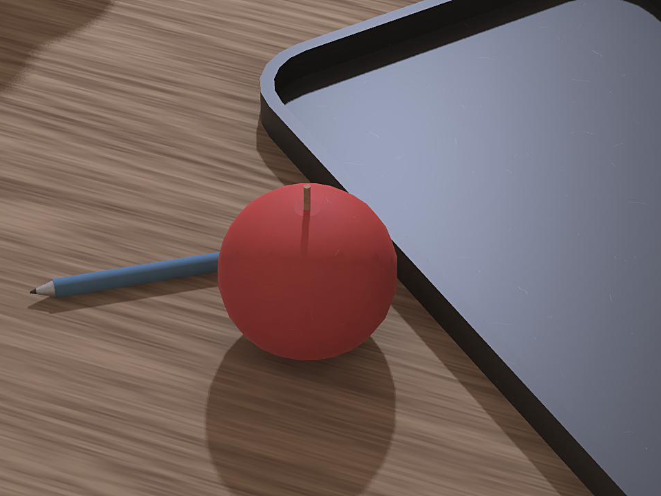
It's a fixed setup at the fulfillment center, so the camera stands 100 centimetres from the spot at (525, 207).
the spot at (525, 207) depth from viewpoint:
100 centimetres
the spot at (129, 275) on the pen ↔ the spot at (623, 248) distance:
18 centimetres
